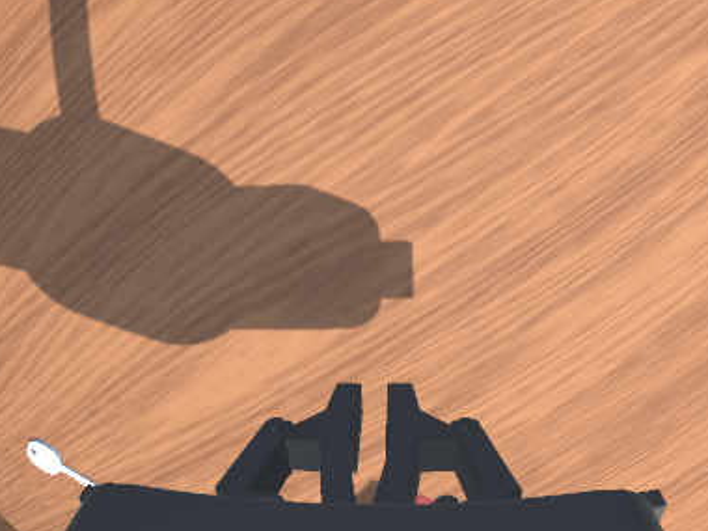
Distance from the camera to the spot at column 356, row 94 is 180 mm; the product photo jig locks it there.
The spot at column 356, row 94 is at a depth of 180 mm.
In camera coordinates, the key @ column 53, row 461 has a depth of 254 mm.
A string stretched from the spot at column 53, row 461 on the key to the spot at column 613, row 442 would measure 291 mm.
